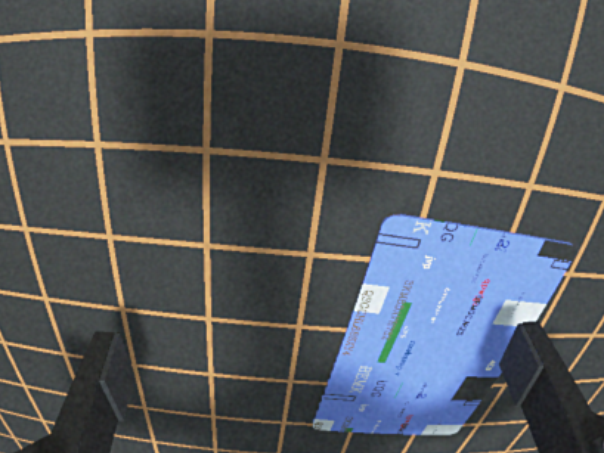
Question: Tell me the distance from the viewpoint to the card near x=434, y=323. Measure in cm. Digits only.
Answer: 12

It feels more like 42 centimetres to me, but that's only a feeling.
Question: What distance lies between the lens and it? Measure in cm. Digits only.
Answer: 12

